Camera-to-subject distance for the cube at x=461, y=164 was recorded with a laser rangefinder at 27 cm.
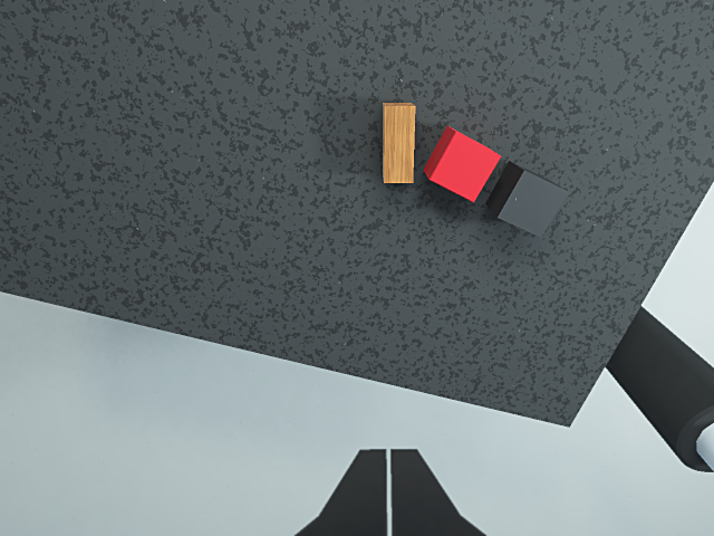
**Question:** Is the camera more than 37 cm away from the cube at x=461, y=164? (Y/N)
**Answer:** N

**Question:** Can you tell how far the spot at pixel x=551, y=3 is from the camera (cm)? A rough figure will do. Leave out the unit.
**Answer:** 26

